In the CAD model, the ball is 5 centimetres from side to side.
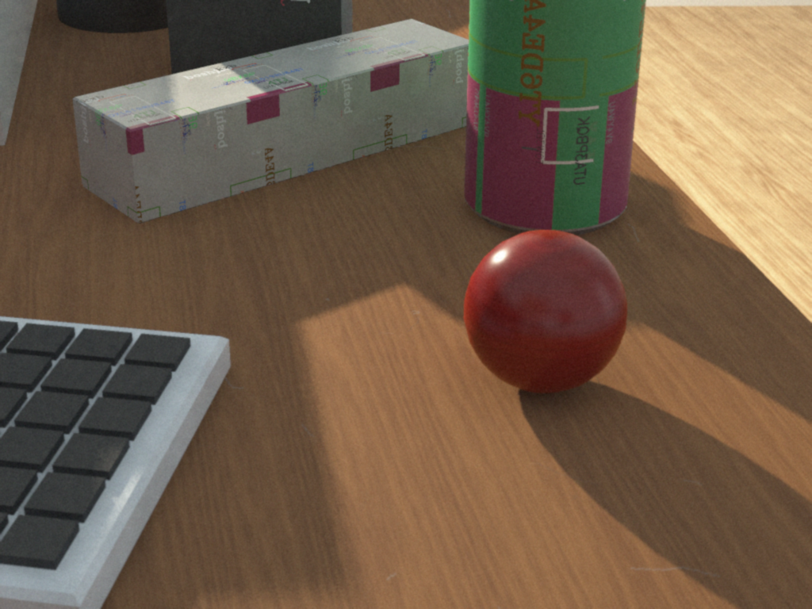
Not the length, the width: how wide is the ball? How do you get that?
True size ≈ 5.0 cm (from the question)
Answer: 5.0 cm
